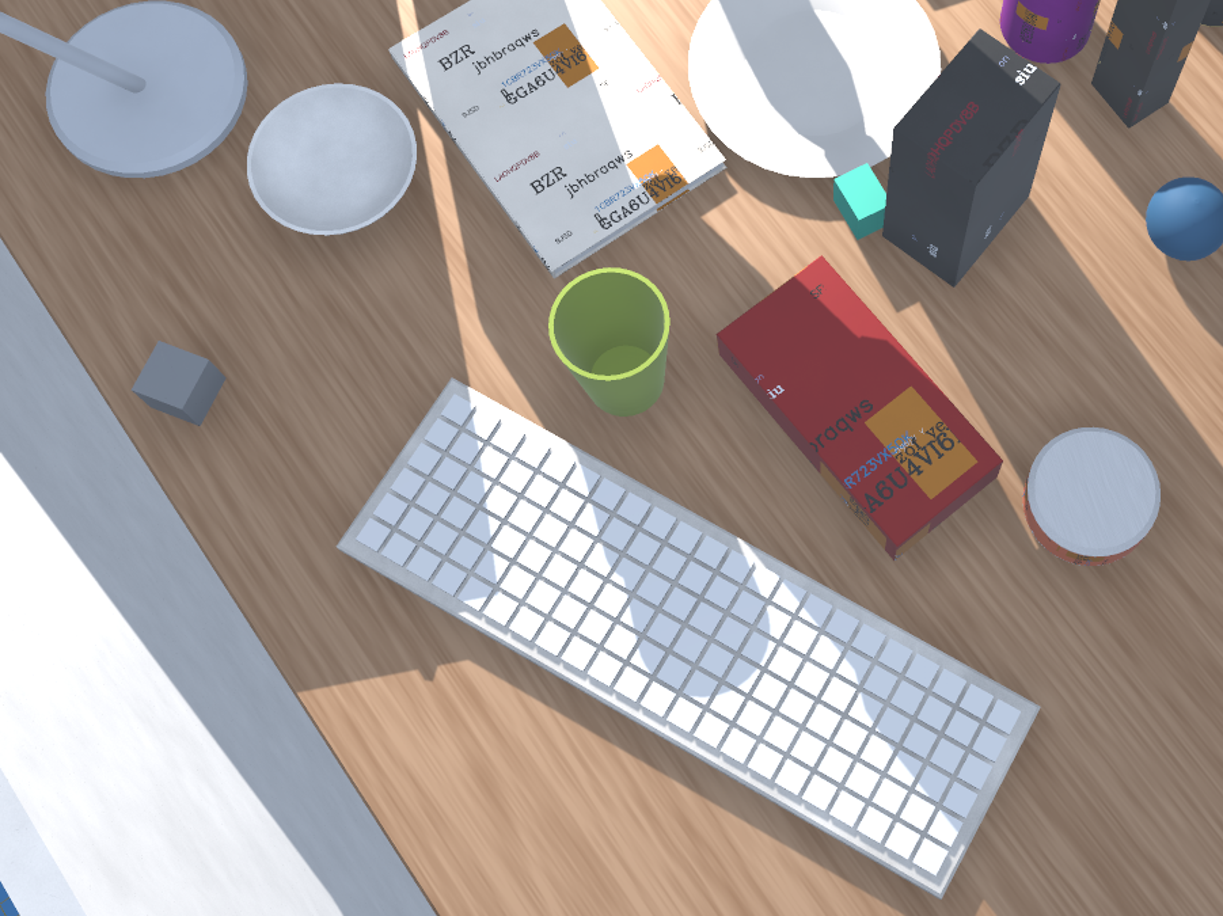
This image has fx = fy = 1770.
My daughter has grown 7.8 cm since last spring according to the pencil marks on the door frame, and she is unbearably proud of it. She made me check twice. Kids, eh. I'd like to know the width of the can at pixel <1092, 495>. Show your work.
Depth ~ 112.1 cm
Edge pixels: (1032, 467), (1151, 526)
Apparent size = sqrt((1151 - 1032)**2 + (526 - 467)**2) = 133 px
Real size = depth * apparent size / focal length = 112.1 * 133 / 1770 = 8.4 cm
